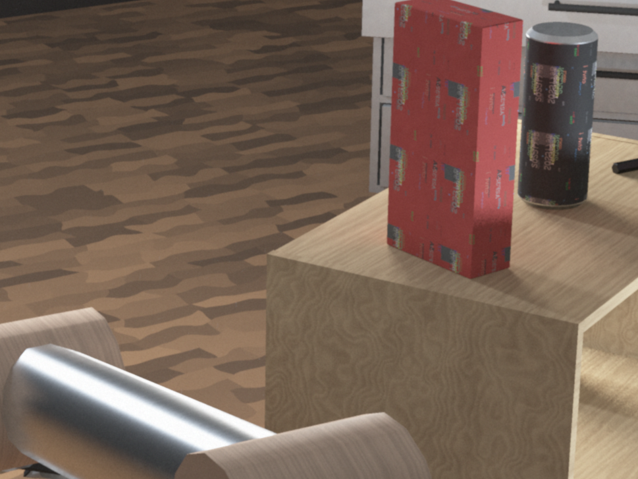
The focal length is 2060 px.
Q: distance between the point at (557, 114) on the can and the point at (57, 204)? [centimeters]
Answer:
188.7 centimetres
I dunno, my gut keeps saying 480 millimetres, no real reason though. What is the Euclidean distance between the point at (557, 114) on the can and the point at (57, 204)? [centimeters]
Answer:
188.7 centimetres
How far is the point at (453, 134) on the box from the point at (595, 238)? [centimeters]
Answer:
16.4 centimetres
